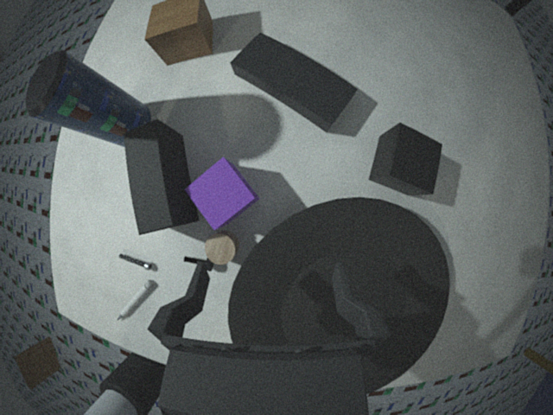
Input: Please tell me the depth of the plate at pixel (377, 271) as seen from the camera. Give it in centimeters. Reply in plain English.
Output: I'd estimate 20.8 centimetres.
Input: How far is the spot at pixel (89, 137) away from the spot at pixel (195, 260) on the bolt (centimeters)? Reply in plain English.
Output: About 21.5 centimetres, straight-line.
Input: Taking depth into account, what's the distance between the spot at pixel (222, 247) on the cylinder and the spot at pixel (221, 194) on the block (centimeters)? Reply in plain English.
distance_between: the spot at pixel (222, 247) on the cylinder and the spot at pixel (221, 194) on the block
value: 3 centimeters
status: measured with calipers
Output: 3 centimetres
